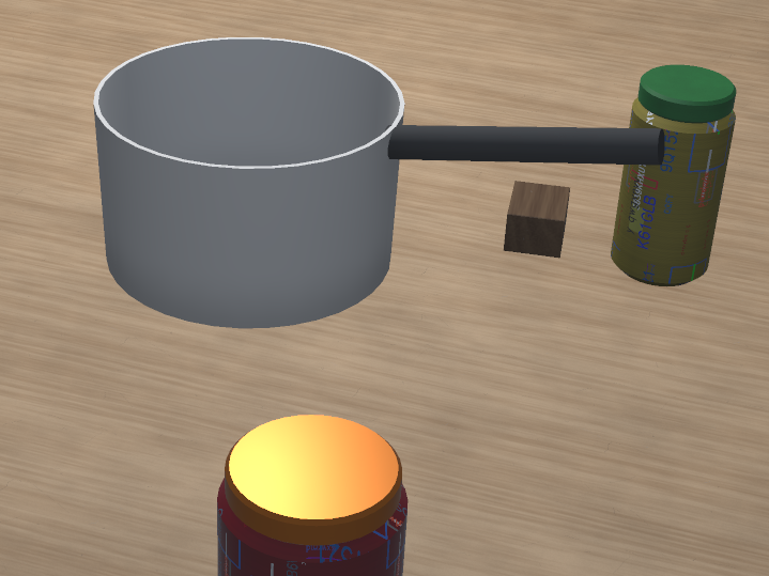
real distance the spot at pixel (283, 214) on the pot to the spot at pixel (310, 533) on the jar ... 12.3 inches
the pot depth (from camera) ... 37.7 inches
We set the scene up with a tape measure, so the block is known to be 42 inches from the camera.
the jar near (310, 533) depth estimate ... 26.9 inches
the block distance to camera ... 42 inches
